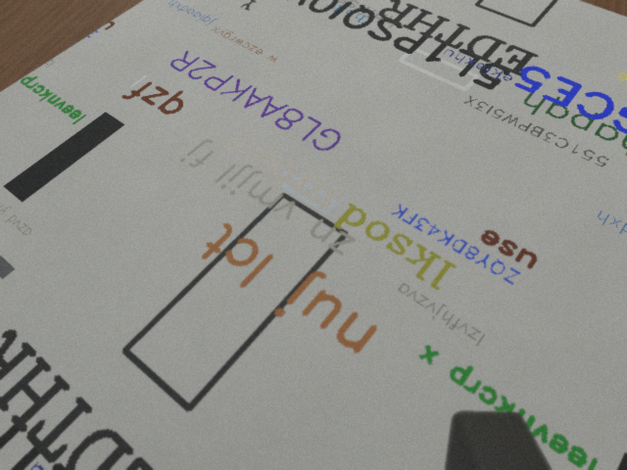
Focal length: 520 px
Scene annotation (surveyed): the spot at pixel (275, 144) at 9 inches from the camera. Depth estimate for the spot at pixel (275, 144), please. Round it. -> 9 inches
